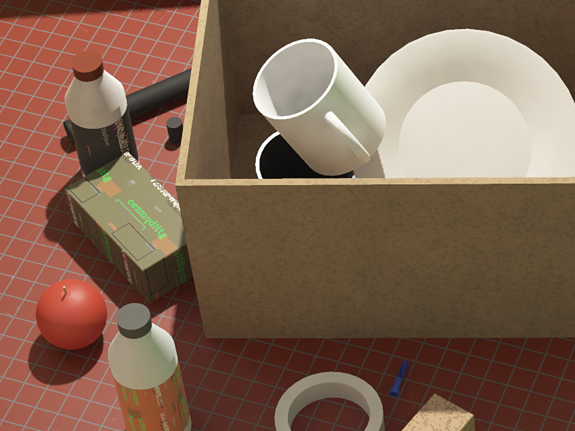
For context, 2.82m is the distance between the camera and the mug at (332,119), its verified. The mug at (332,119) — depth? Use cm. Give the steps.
Depth ≈ 282.0 cm (from the question)
There's nothing to calculate: the depth is 282.0 cm.
